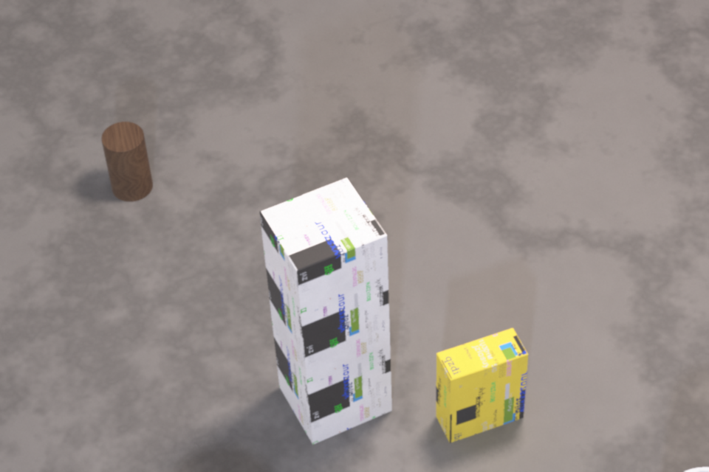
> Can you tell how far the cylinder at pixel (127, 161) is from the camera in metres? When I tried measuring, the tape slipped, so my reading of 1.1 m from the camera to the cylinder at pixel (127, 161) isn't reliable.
1.5 m.
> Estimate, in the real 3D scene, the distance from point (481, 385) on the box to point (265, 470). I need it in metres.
0.2 m.
